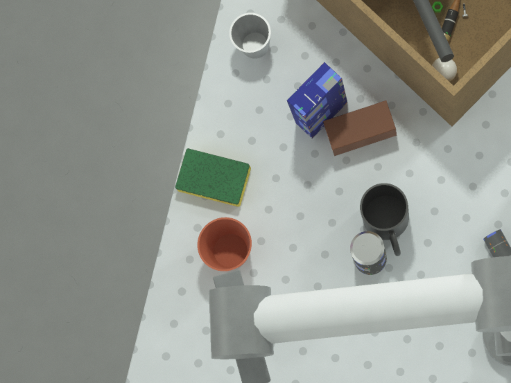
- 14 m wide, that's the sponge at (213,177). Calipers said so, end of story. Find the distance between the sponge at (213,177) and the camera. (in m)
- ~2.52 m.
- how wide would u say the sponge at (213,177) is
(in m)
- I think there's been a mix-up: it looks like 0.07 m, not 14 m.
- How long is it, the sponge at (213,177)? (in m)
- ~0.11 m.
